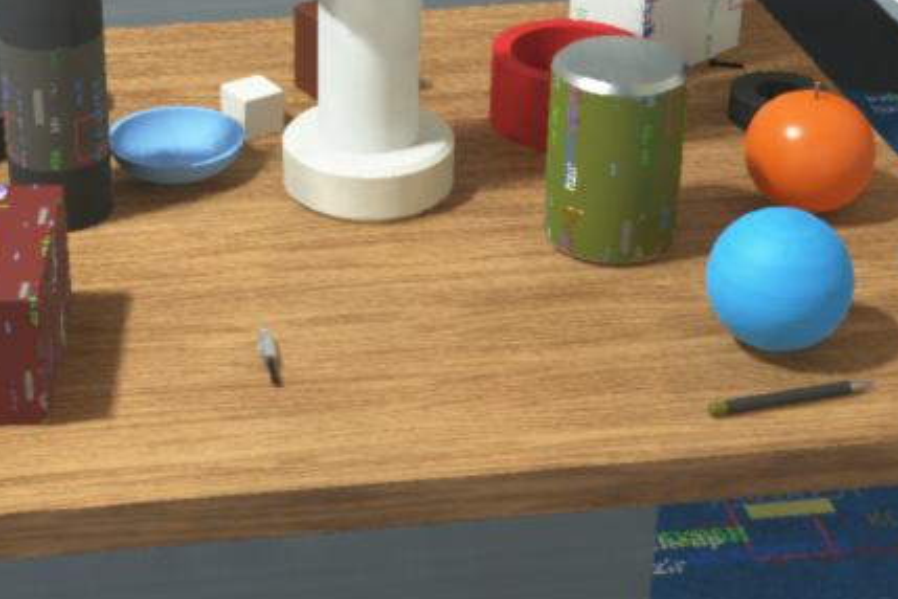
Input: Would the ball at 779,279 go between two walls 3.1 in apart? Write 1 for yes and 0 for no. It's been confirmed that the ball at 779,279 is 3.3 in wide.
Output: 0
